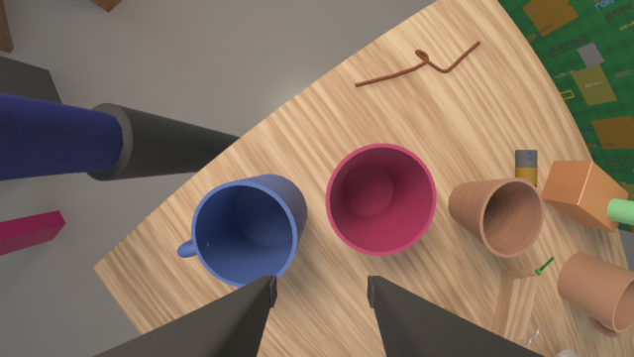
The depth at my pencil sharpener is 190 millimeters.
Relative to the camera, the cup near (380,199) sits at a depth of 318 millimeters.
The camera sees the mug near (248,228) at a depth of 324 millimeters.
